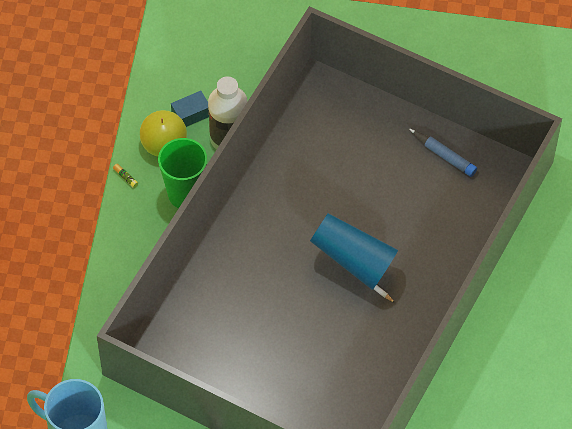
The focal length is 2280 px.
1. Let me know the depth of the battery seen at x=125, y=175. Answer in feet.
11
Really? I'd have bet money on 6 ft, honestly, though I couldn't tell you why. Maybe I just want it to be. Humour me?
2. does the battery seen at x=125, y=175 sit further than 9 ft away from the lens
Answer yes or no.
yes
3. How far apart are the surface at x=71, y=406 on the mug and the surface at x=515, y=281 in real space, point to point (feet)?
2
